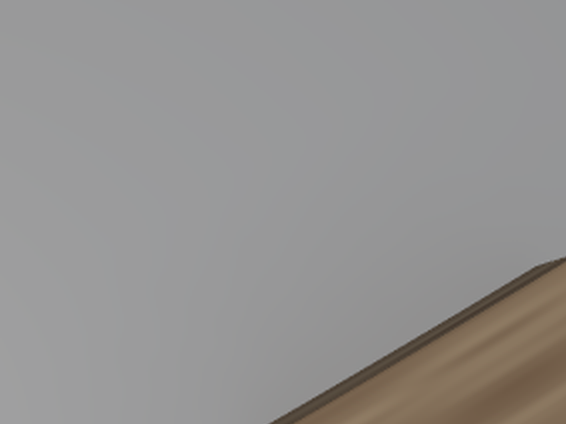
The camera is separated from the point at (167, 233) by 0.15 meters.
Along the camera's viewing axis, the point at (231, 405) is 0.14 meters out.
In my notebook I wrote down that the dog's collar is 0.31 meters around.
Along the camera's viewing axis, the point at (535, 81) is 0.15 meters out.
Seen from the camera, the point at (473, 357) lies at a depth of 0.12 meters.
